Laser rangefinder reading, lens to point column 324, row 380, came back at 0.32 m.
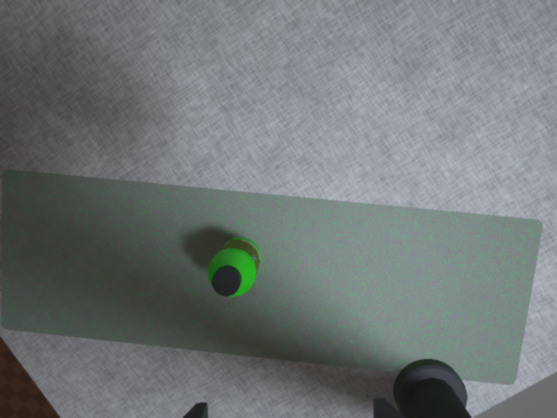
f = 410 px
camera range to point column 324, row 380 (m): 0.32
